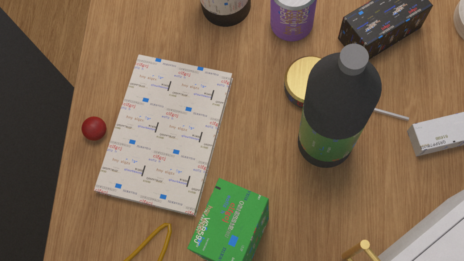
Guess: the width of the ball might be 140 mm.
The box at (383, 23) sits 825 mm from the camera.
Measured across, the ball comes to 39 mm.
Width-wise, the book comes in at 168 mm.
